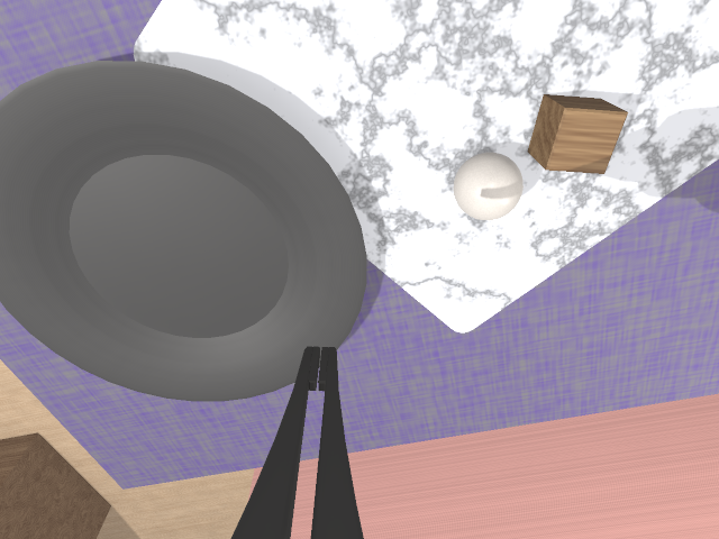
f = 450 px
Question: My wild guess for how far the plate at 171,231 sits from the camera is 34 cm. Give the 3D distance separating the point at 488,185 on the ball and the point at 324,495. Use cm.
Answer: Close to 17.6 cm.

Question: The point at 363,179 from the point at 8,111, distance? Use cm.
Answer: Close to 18.2 cm.

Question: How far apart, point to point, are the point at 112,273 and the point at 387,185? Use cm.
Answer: Close to 18.5 cm.

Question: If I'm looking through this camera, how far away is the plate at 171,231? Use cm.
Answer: It's roughly 27.5 cm from the lens.

